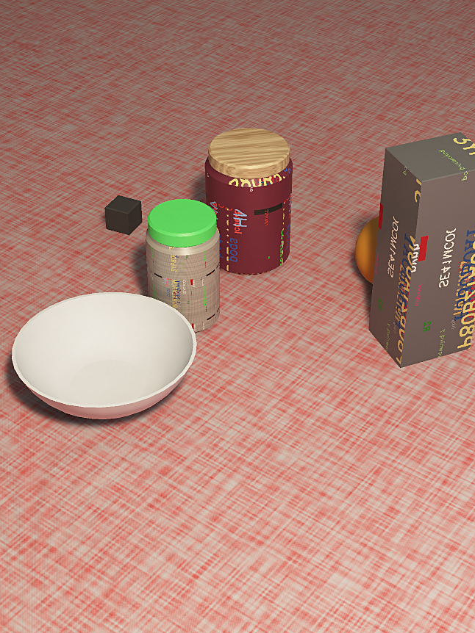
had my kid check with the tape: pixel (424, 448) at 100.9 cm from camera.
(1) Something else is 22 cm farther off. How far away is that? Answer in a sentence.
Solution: That would be 122.9 cm.
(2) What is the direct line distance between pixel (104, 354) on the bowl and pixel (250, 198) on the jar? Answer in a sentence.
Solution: Measured in 3D, the distance from pixel (104, 354) on the bowl to pixel (250, 198) on the jar is 21.4 cm.
